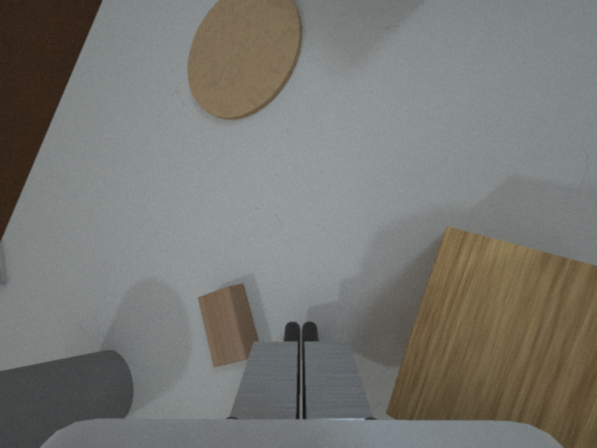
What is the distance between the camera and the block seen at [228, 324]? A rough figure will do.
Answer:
~16 cm
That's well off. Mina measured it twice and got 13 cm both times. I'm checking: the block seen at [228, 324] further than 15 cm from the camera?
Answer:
Nope
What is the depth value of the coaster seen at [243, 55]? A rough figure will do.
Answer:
~15 cm
